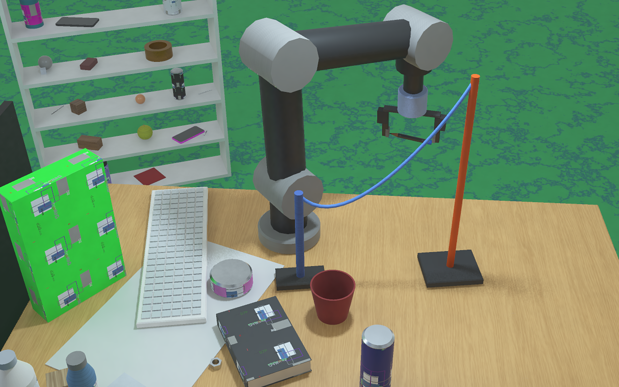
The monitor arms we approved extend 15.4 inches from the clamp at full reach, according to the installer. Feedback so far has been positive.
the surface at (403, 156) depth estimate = 141.6 inches
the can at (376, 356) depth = 46.6 inches
